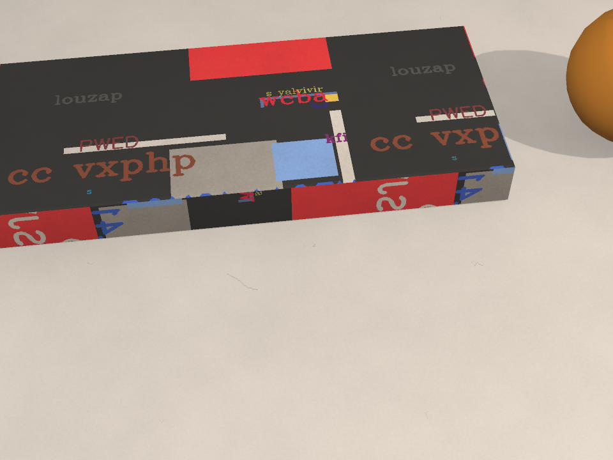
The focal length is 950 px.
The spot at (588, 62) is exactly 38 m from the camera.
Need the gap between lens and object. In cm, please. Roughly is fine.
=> I think there's been a mix-up: it looks like 38 centimeters, not 38 m.
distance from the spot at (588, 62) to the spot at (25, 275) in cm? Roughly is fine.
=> Approx. 24 centimeters
